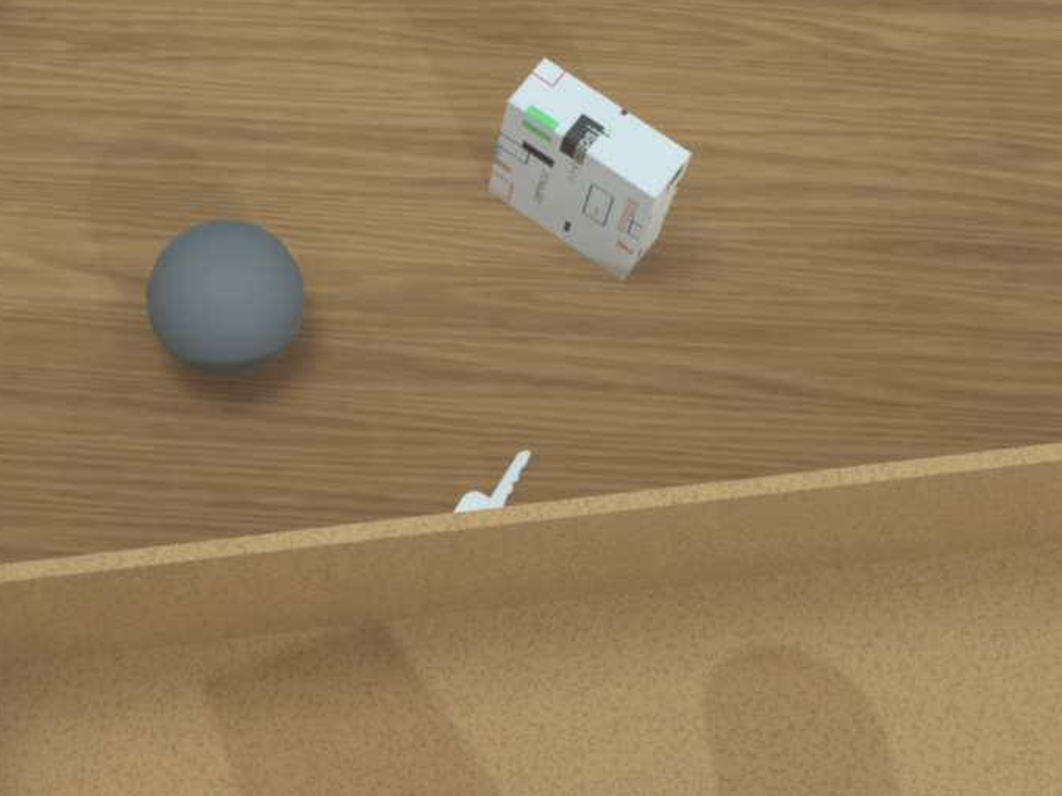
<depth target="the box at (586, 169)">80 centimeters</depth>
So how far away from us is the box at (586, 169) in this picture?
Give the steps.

Distance from the camera: about 80.0 cm, as given
So the depth is 80.0 cm.
